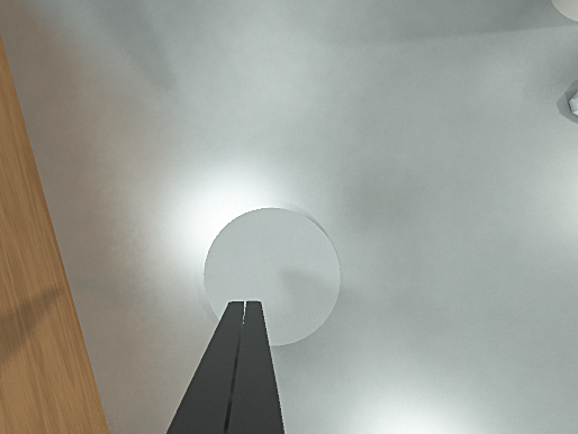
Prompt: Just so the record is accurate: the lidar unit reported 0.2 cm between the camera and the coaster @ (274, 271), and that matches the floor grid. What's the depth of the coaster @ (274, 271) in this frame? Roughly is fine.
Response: I think there's been a mix-up: it looks like 0.2m, not 0.2 cm.

